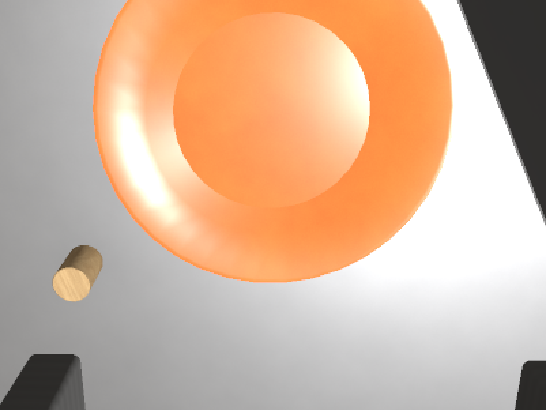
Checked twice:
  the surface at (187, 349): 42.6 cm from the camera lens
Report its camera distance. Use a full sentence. Measured from the camera, the surface at (187, 349) is 42.6 cm away.
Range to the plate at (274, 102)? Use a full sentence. The z-distance from the camera to the plate at (274, 102) is 36.4 cm.
